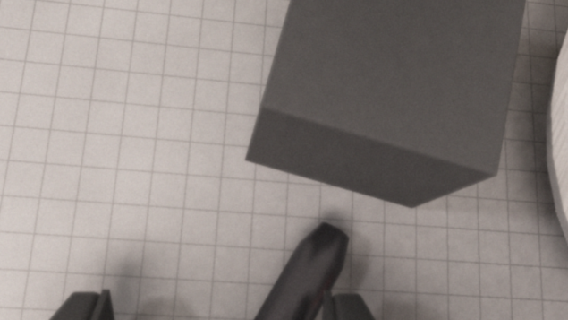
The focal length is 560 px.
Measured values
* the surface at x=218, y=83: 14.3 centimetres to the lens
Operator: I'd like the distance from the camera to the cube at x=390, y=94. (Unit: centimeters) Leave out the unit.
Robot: 10.1
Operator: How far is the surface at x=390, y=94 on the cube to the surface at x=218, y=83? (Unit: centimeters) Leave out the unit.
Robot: 5.6
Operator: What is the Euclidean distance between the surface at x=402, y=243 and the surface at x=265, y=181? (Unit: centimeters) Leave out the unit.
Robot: 3.8
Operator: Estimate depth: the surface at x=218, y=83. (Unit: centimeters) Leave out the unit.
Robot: 14.3
